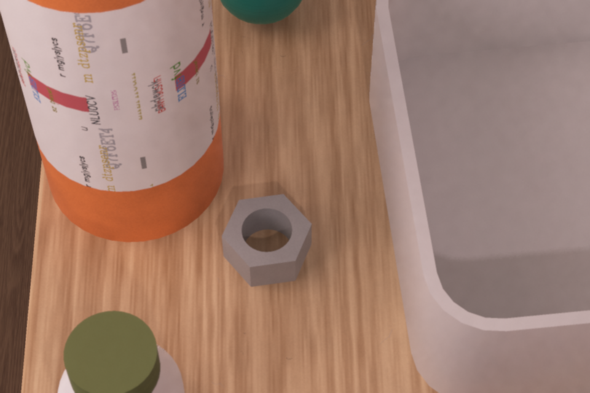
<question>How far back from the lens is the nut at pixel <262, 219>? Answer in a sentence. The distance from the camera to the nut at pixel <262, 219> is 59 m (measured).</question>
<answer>That 59 m doesn't fit this picture. I'd estimate 58.7 cm.</answer>
